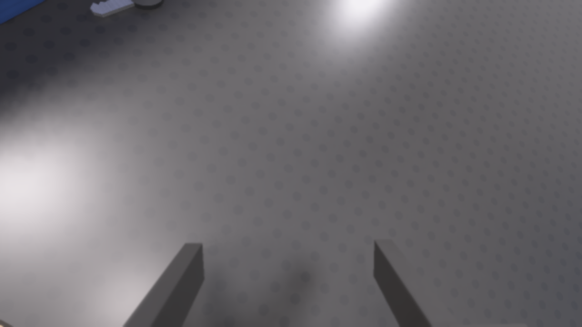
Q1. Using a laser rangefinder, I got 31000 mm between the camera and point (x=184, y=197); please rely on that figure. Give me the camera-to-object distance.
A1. About 163 mm, going by the photo. Is 31000 mm a typo?

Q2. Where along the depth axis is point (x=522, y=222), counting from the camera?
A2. Roughly 216 mm.

